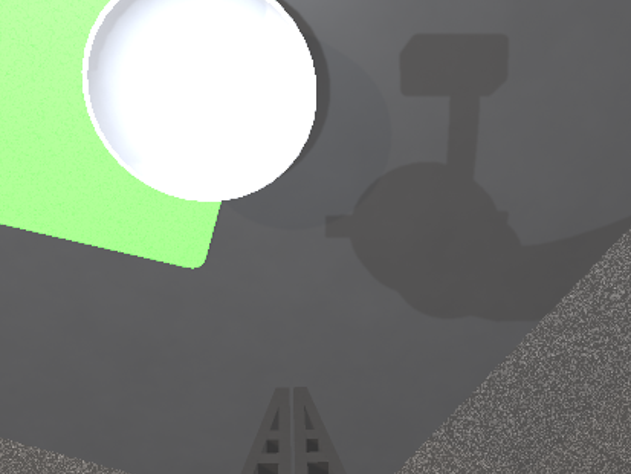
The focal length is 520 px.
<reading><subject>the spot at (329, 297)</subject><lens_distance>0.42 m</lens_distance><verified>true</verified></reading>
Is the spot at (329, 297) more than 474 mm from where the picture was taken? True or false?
false

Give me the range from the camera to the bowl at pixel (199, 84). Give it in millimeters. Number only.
324

